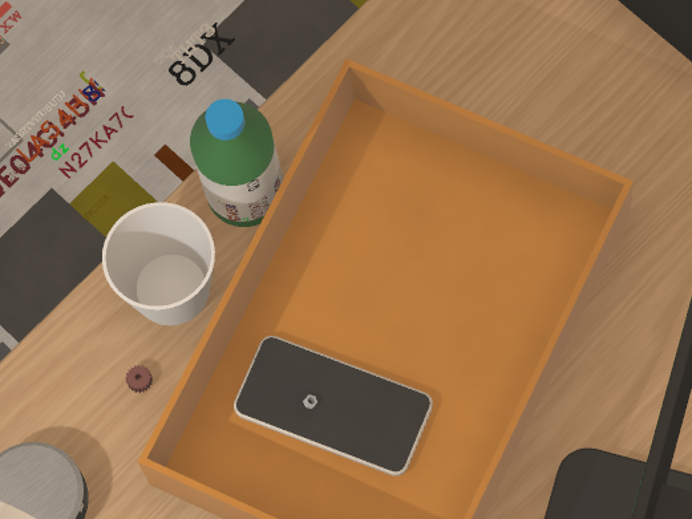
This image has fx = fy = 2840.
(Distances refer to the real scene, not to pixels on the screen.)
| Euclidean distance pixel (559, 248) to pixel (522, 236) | 0.03 m |
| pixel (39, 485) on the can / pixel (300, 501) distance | 0.21 m |
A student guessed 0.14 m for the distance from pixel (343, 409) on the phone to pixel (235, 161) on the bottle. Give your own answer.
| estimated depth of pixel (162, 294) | 2.37 m |
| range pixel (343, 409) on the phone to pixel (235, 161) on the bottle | 0.23 m |
